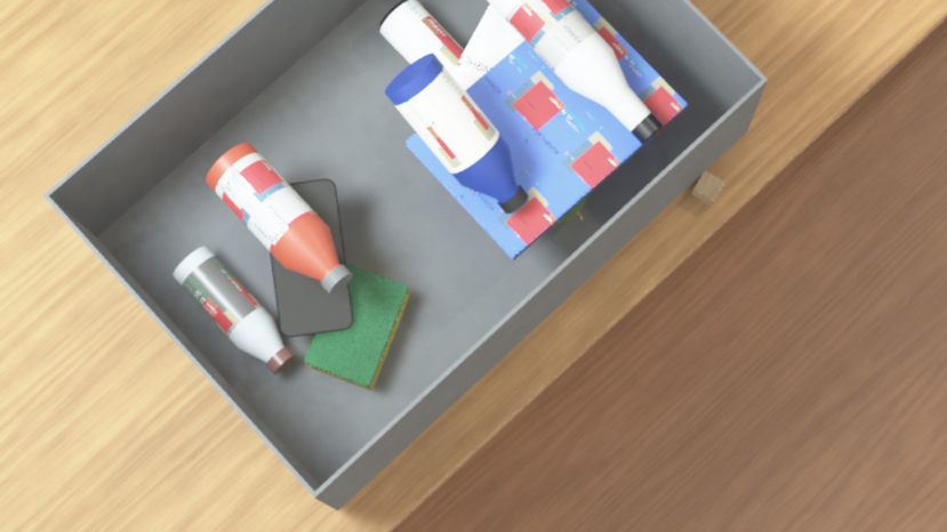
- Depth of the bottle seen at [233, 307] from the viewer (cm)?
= 213
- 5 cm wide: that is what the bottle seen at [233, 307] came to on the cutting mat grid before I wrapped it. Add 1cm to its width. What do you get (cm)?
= 6
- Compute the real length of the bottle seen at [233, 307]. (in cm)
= 16
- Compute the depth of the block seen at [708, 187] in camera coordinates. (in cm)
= 230
